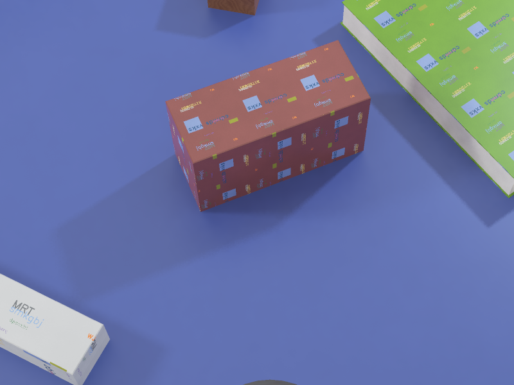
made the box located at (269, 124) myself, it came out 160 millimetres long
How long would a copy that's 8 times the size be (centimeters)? 128
